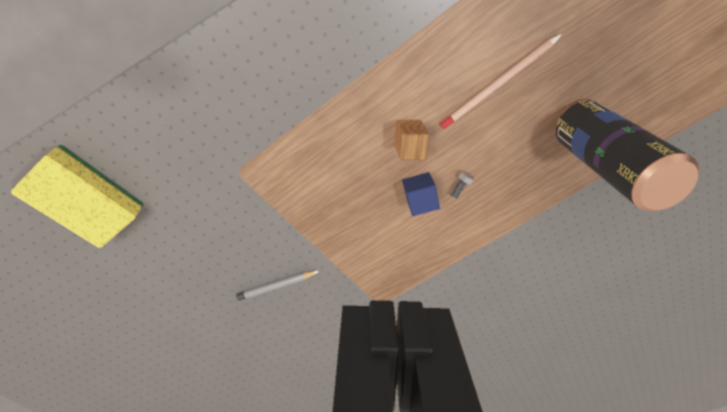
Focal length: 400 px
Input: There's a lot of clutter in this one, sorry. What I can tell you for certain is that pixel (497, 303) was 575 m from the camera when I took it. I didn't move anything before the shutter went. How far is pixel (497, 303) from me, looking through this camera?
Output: That 575 m doesn't fit this picture. I'd estimate 575 mm.
